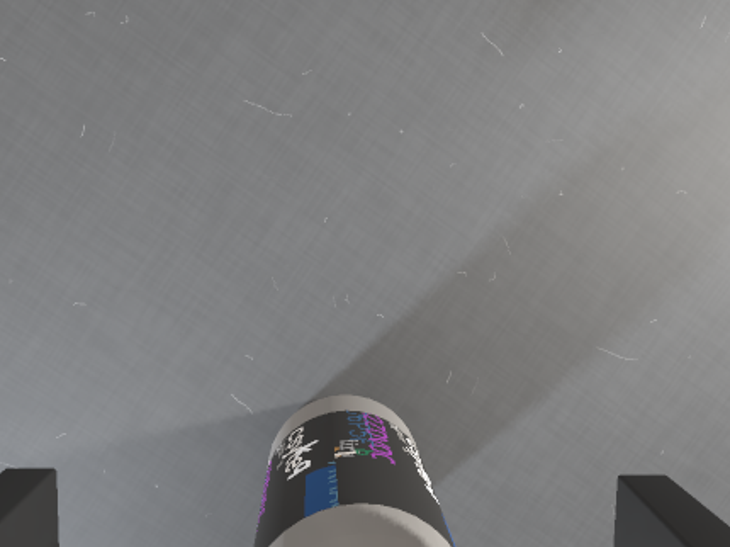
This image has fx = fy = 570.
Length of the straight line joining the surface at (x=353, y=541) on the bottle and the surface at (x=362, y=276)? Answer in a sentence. That's roughly 3.8 inches.
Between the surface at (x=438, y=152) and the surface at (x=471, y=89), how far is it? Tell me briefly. Roughly 1 inch in a straight line.
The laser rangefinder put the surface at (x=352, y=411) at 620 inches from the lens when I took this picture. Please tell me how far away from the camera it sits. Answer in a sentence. Roughly 7.8 inches. The 620 inches figure must have the wrong number or unit.
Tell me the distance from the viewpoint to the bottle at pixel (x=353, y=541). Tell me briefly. 5.1 inches or so.
